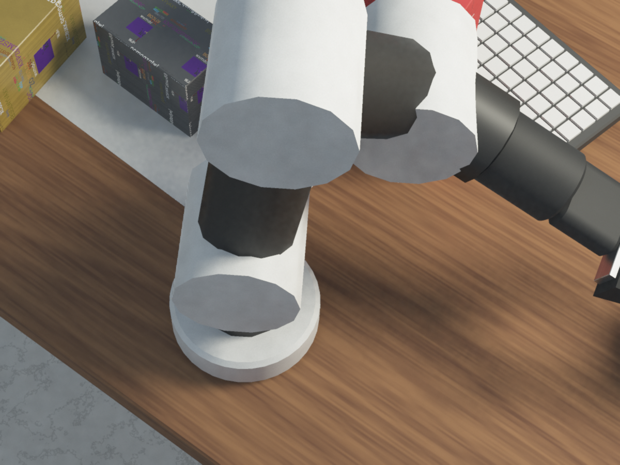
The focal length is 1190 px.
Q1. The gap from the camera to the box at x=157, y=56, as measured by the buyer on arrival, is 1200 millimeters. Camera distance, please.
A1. 1200 millimeters, going by the figure you gave.

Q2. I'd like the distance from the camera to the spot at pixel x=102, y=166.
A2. It's 1238 millimeters away.

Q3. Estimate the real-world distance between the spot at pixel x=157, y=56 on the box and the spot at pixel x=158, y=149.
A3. Straight line: 104 millimeters.

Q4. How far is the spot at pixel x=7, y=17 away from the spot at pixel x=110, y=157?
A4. I get 177 millimeters.

